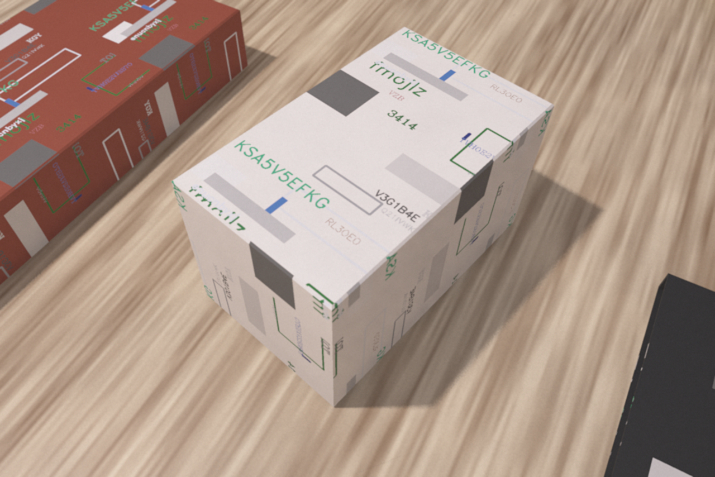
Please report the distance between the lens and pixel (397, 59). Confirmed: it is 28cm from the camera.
28cm
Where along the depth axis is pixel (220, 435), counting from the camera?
about 25.4cm
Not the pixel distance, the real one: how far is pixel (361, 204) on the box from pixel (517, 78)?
about 22.3cm
